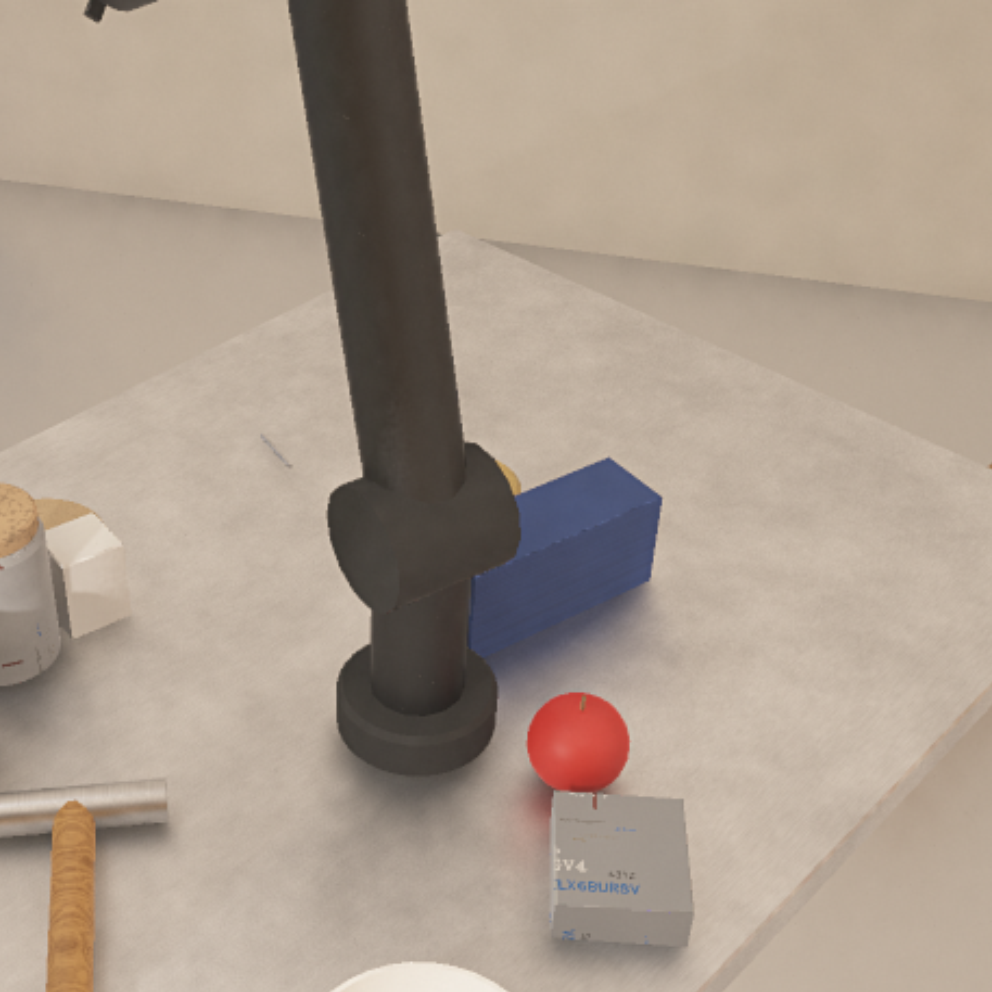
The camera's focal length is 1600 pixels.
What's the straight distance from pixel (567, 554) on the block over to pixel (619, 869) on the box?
Roughly 248 millimetres.
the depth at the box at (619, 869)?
Roughly 909 millimetres.
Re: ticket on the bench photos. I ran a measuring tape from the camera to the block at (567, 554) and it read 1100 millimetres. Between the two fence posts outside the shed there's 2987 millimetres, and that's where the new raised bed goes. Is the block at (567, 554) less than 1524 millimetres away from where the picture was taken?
Yep.
